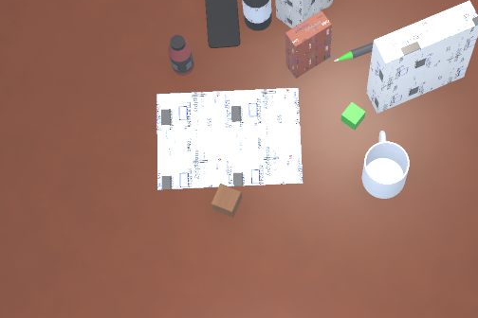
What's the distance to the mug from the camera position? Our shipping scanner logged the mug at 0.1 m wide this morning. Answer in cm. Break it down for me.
Physical size ≈ 10.0 cm (given)
Edge pixels: (364, 159), (407, 171)
Size in the image = √((407 - 364)² + (171 - 159)²) = 45 px
Focal length ≈ 1200 px
Depth = focal length × physical size / size in the image = 1200 × 10.0 / 45 = 266.7 cm
